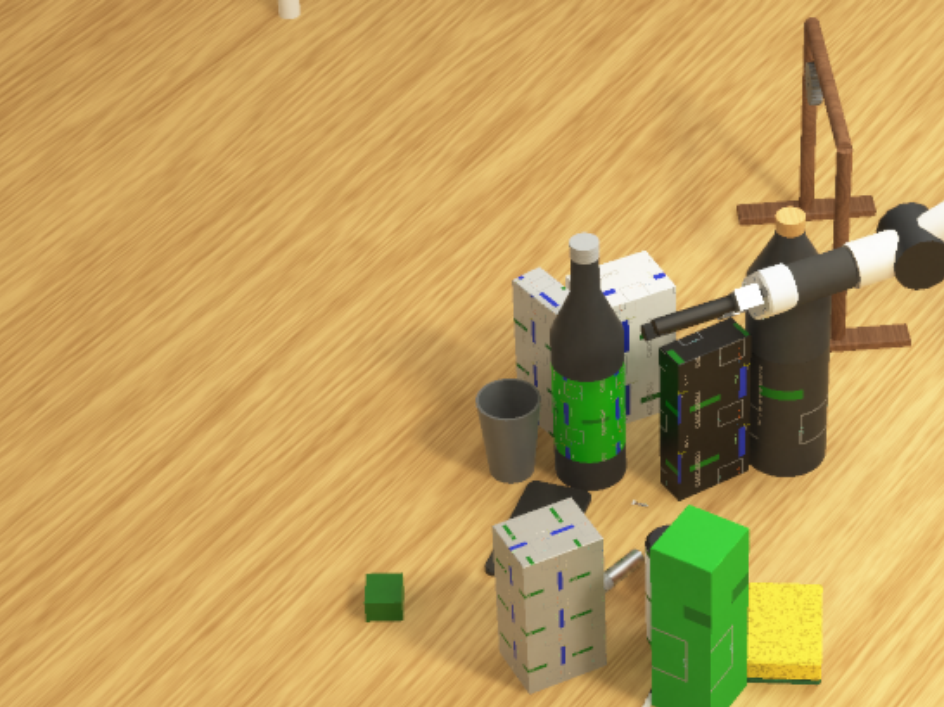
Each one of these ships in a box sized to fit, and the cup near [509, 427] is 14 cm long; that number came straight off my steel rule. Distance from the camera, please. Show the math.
Real span ≈ 14.0 cm (as stated)
Edge pixels: (508, 379), (508, 483)
Apparent span = 483 - 379 = 104 px
Focal length ≈ 2970 px
Depth = focal length * real span / apparent span = 2970 * 14.0 / 104 = 399.8 cm
